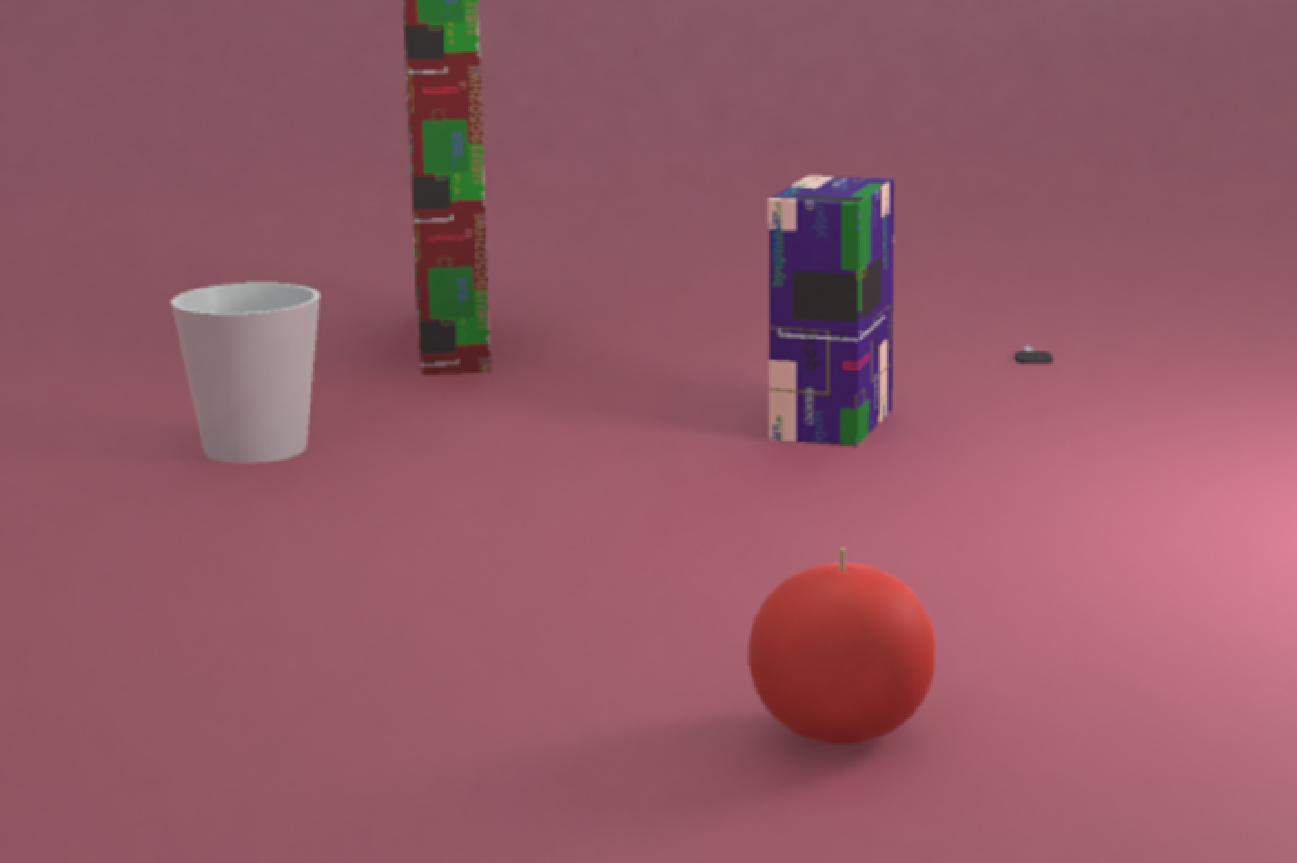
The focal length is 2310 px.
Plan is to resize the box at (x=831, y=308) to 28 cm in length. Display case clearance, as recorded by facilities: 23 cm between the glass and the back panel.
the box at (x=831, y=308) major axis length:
17 cm.
